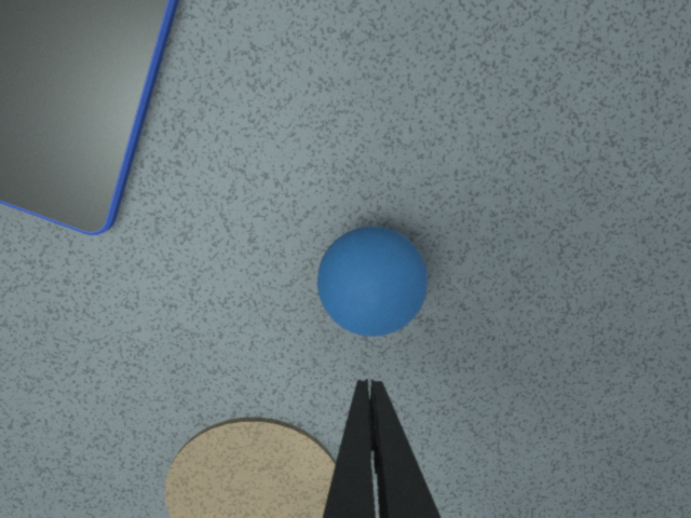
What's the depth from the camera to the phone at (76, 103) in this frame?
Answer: 209 millimeters
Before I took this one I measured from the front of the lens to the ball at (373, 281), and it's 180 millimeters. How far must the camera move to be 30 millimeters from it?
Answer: 150 millimeters
